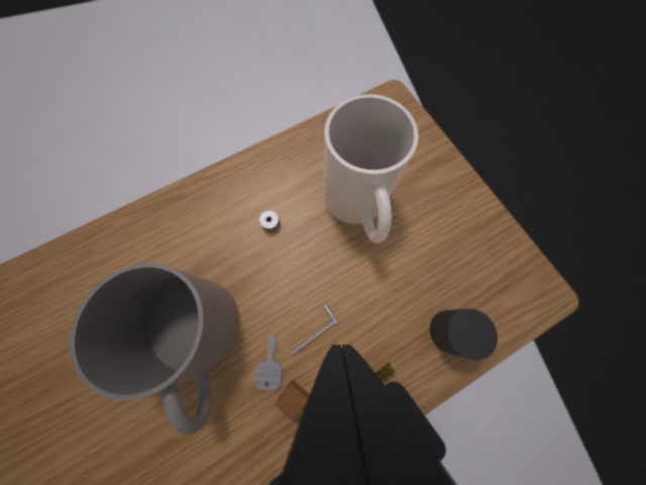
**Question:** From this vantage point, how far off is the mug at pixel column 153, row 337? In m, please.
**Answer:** 0.252

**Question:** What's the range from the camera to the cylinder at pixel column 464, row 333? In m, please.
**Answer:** 0.22

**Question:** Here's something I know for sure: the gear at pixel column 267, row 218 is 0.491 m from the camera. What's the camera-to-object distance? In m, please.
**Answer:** 0.491

